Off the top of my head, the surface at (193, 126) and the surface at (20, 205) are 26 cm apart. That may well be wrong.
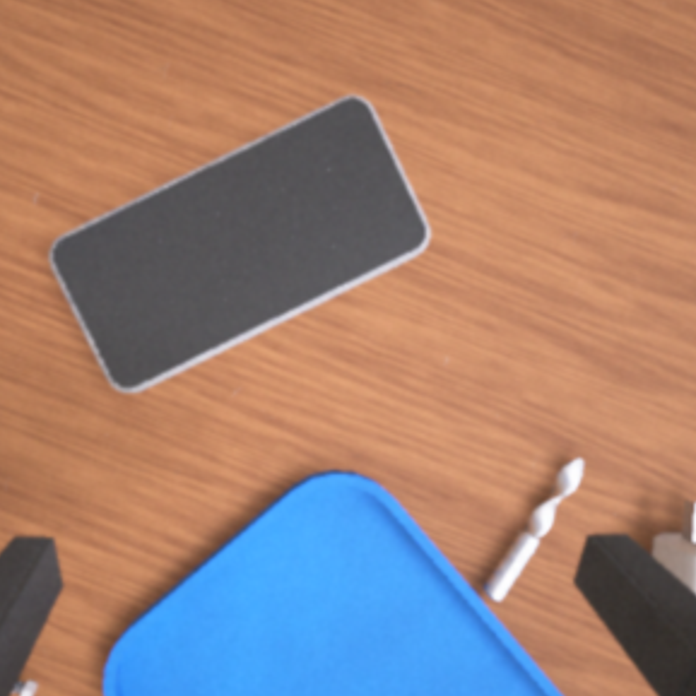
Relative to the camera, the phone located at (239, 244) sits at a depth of 22.6 cm.
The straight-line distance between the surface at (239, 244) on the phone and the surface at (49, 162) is 9.4 cm.
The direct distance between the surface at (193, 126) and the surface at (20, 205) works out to 8.6 cm.
